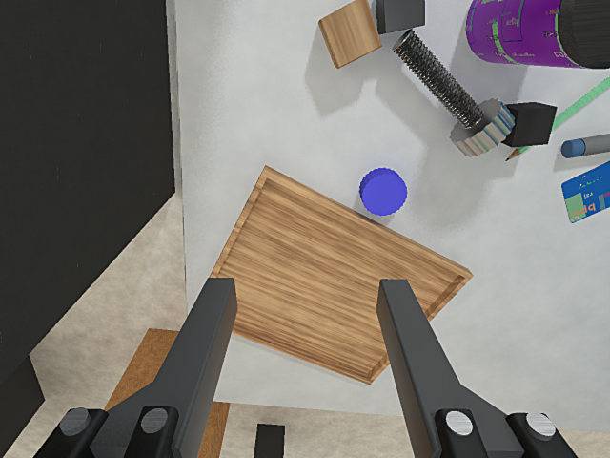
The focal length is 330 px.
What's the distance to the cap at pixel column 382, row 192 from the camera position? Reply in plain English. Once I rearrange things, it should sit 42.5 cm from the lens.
The cap at pixel column 382, row 192 has a depth from the camera of 32.8 cm.
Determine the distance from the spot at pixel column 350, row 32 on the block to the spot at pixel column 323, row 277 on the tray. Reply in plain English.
The direct distance between the spot at pixel column 350, row 32 on the block and the spot at pixel column 323, row 277 on the tray works out to 25 cm.
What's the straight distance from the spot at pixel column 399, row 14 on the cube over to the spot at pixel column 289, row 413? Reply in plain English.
As the crow flies, the spot at pixel column 399, row 14 on the cube to the spot at pixel column 289, row 413 is 189.2 cm.
